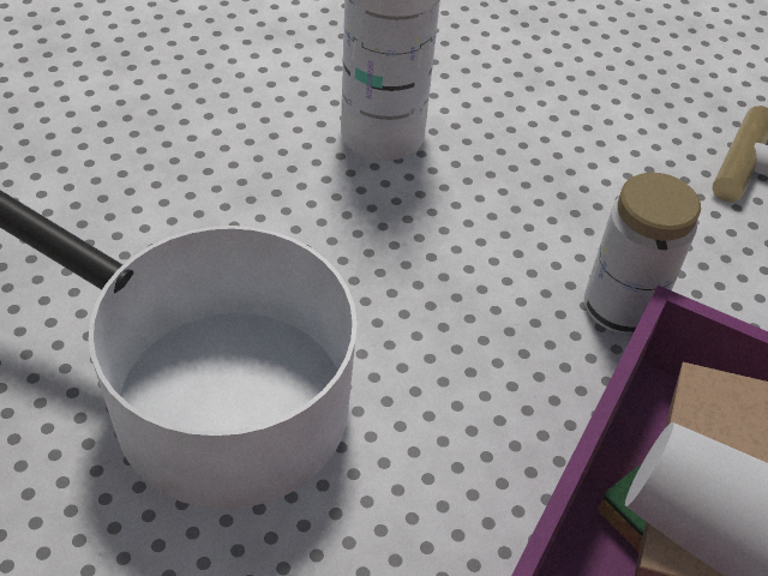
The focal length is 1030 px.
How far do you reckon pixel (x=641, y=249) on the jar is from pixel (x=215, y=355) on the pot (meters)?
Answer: About 0.314 m
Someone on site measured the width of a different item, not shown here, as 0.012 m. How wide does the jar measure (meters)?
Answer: About 0.058 m
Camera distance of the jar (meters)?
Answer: About 0.716 m
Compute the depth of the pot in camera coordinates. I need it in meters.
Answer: About 0.754 m
